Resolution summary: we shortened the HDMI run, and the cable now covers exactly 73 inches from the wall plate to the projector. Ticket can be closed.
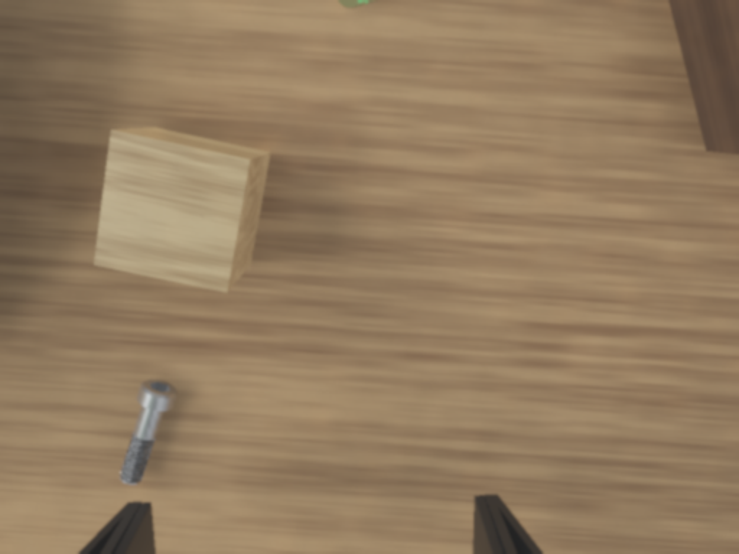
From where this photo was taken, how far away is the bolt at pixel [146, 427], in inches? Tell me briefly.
7 inches or so.
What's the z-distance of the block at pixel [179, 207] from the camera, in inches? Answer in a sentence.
I'd say 6 inches.
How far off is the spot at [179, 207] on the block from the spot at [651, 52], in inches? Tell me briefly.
Roughly 4 inches in a straight line.
